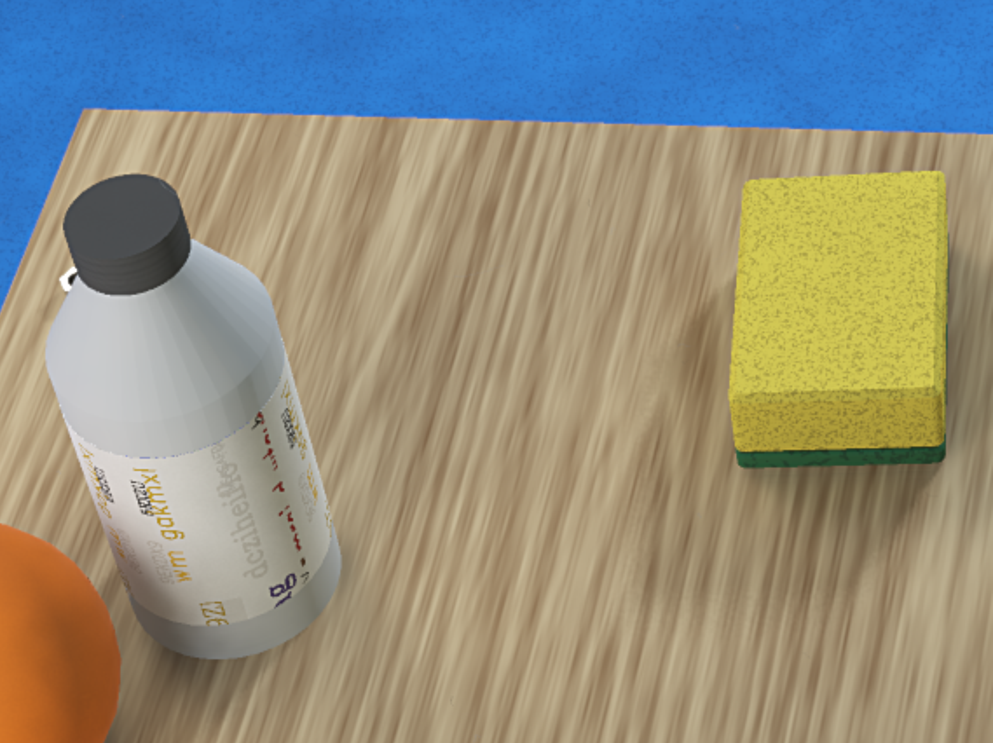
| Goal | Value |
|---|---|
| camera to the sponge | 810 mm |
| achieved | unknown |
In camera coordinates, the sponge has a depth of 898 mm.
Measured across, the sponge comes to 57 mm.
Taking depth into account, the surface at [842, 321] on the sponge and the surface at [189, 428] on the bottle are 190 mm apart.
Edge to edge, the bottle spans 59 mm.
